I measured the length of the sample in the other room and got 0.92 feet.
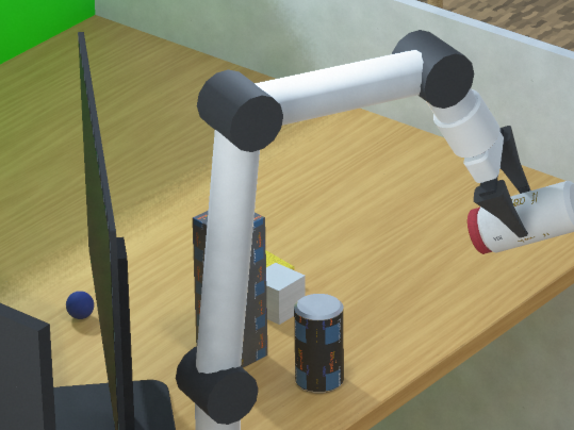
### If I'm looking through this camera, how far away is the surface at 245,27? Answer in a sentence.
The depth at the surface at 245,27 is 17.2 feet.

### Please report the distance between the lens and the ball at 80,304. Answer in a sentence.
The camera is separated from the ball at 80,304 by 15 feet.

